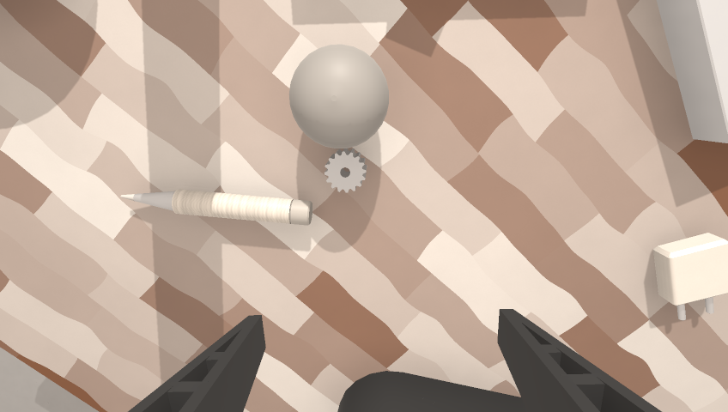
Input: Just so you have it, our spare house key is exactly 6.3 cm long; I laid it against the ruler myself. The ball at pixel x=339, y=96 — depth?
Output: 18 cm
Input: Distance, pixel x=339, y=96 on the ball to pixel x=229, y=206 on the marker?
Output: 11.2 cm
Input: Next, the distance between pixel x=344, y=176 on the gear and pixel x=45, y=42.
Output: 20.9 cm
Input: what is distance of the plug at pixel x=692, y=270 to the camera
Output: 24.3 cm
